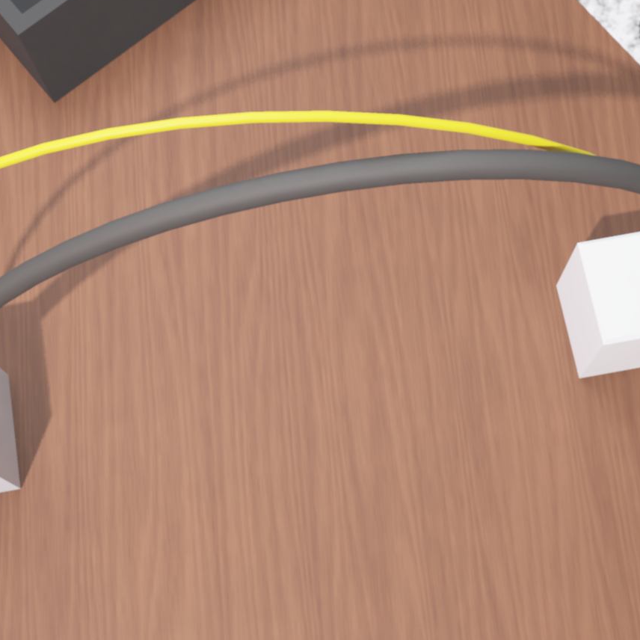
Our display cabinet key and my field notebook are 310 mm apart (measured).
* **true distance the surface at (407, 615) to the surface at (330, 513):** 64 mm
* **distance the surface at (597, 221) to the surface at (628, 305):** 99 mm
